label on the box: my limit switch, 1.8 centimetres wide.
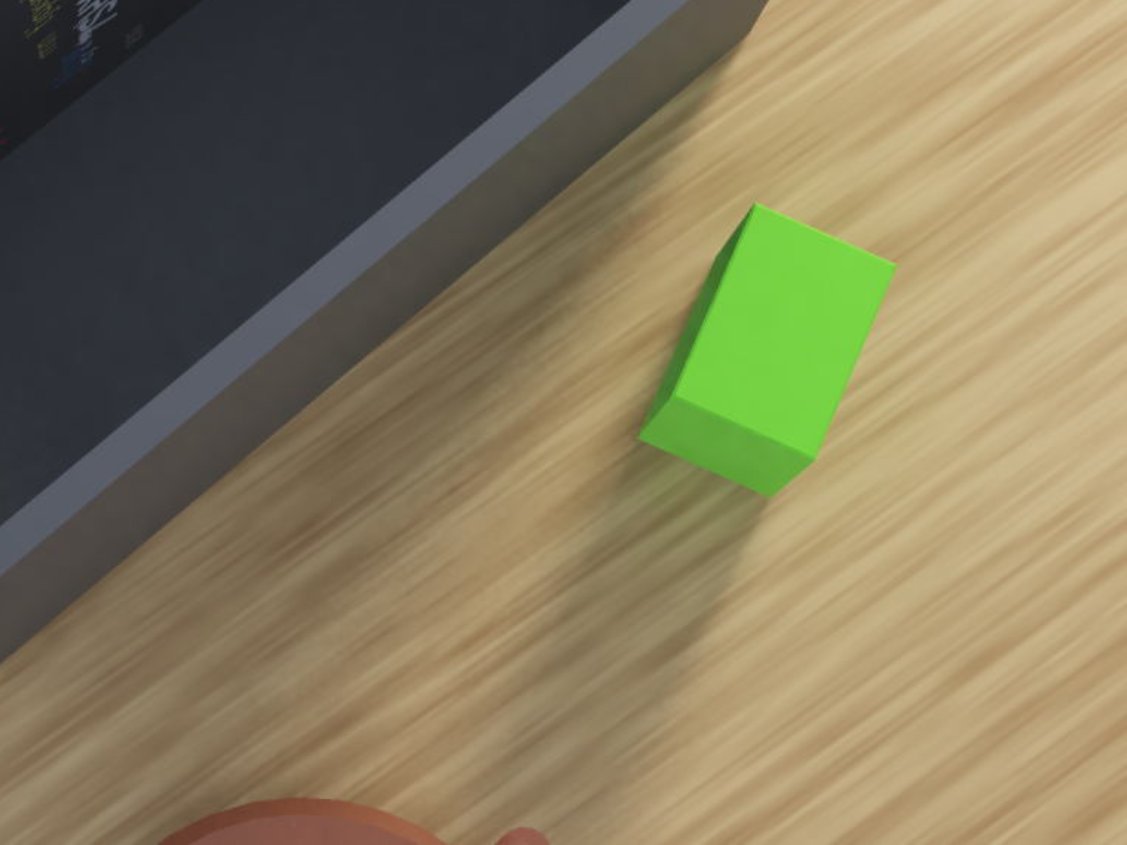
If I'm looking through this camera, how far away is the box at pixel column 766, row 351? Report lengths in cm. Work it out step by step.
Physical span ≈ 4.8 cm
Edge pixels: (689, 318), (845, 386)
Span in pixels = √((845 - 689)² + (386 - 318)²) = 170 px
Focal length ≈ 3620 px
Depth = focal length · physical span / span in pixels = 3620 · 4.8 / 170 = 102.2 cm
